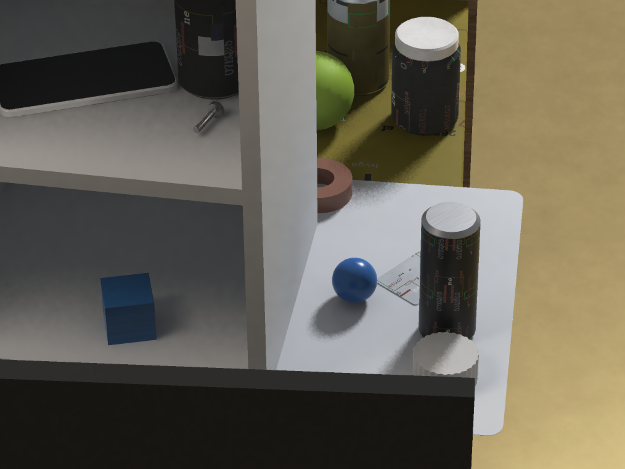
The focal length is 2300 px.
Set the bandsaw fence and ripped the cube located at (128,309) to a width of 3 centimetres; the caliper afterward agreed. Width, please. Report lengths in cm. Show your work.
Real size = 3.0 cm (your figure)
There's nothing to calculate: the width is 3.0 cm.
